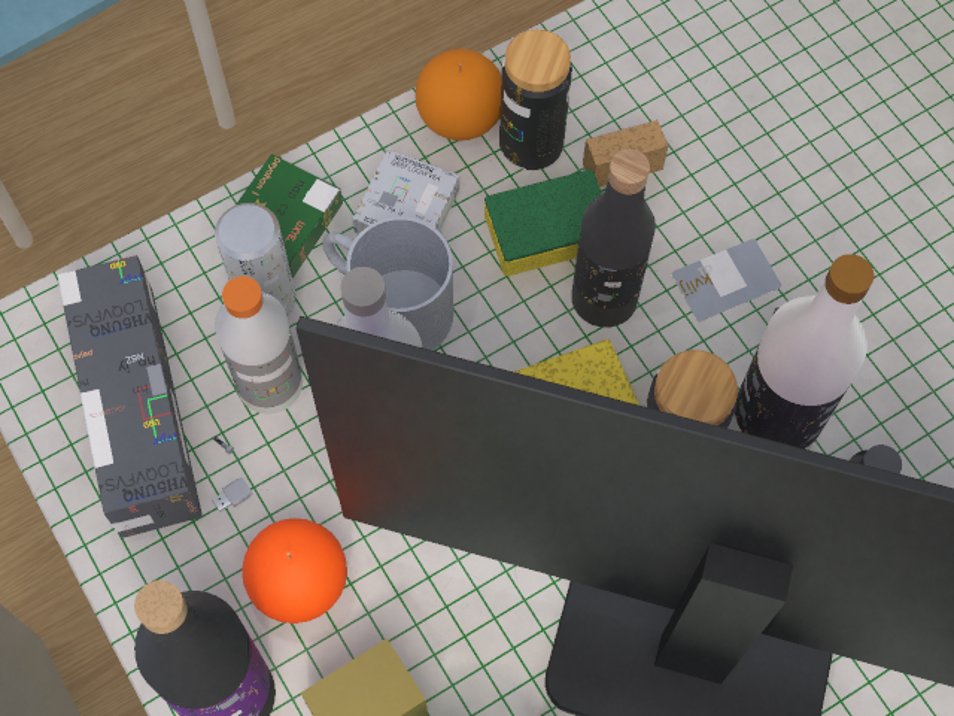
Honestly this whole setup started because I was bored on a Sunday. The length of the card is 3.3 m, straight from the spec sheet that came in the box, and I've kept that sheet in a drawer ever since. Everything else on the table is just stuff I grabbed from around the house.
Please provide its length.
3.3 m can't be right. It looks like about 3.3 inches.
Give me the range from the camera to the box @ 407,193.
54 inches
